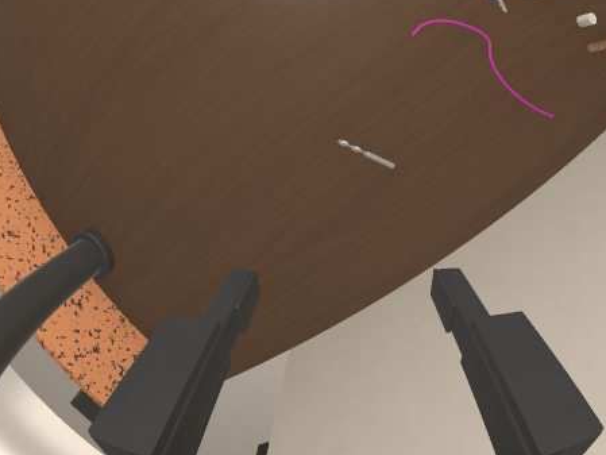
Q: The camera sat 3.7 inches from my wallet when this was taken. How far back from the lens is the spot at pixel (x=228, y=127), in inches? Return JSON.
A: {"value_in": 14.9}
